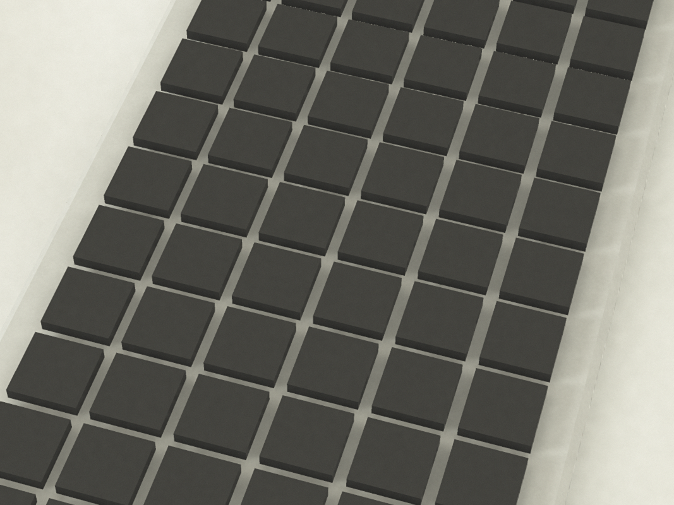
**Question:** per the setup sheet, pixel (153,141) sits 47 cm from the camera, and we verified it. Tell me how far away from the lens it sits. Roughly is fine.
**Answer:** 47 cm.

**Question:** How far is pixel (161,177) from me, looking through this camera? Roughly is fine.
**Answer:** 46 cm.

